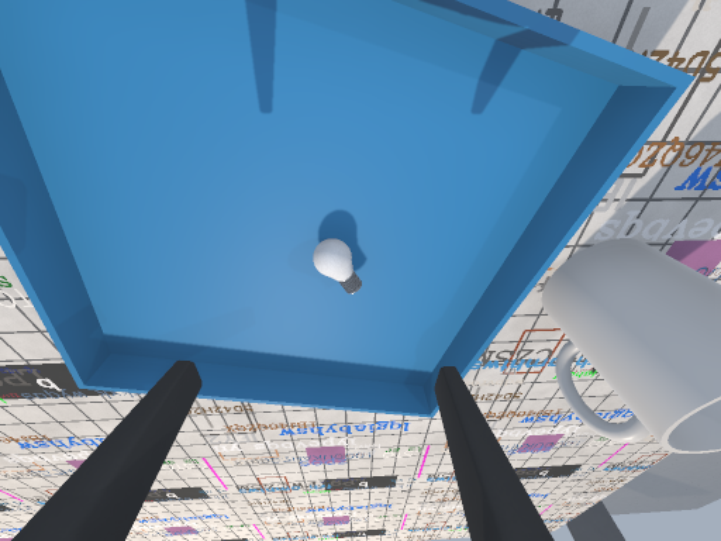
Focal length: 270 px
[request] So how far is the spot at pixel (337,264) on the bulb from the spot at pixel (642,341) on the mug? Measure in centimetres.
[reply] 16
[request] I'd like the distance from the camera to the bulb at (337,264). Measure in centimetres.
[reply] 15.1
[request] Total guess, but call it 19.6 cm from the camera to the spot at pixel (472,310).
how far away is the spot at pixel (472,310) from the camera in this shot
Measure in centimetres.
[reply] 20.7
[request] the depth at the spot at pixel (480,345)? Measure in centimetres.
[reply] 19
